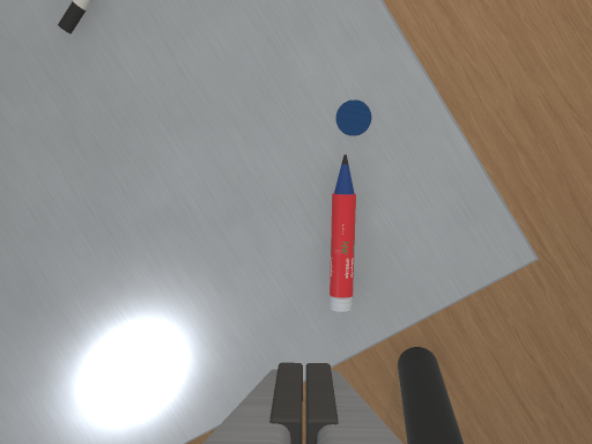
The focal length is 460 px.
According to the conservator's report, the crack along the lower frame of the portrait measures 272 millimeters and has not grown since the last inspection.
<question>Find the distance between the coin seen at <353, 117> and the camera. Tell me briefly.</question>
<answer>Somewhere near 329 millimeters.</answer>
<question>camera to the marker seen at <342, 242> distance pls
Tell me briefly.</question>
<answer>327 millimeters.</answer>
